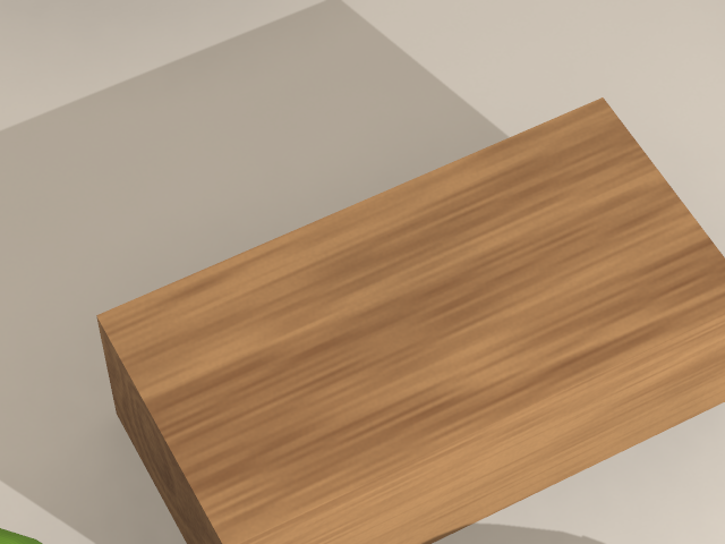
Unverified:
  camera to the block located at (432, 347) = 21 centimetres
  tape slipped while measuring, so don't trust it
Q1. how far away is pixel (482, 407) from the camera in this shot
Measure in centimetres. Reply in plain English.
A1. Its depth is about 37.3 cm.

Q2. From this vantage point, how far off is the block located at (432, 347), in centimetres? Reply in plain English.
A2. It's 38 cm away.

